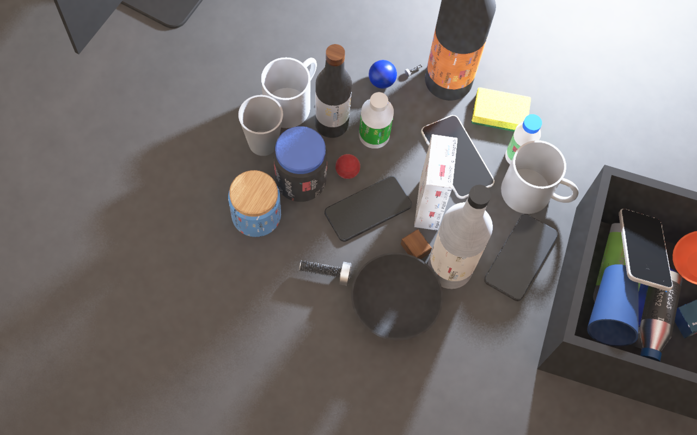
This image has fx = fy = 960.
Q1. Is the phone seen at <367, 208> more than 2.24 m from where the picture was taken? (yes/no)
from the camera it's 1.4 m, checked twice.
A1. no

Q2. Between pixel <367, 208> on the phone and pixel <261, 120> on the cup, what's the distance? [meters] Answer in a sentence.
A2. As the crow flies, pixel <367, 208> on the phone to pixel <261, 120> on the cup is 0.21 m.

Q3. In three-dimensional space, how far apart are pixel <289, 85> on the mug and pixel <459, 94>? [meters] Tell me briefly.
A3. Straight-line distance, pixel <289, 85> on the mug to pixel <459, 94>: 0.26 m.

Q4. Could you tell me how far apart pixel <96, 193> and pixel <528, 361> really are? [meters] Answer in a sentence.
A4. In the real scene, pixel <96, 193> and pixel <528, 361> are separated by 0.67 m, point to point.

